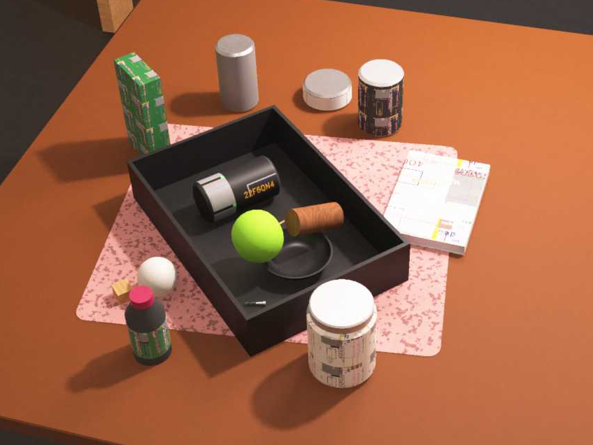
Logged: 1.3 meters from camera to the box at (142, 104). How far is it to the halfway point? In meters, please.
Going by the figure you gave, it's 0.65 meters.
